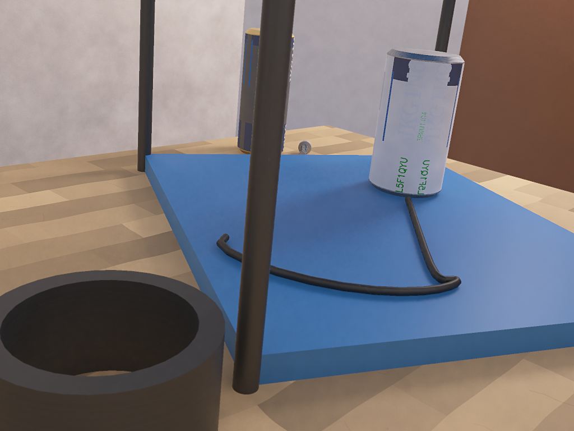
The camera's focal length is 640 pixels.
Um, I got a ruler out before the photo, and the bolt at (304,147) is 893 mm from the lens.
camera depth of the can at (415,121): 664 mm
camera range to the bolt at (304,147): 893 mm
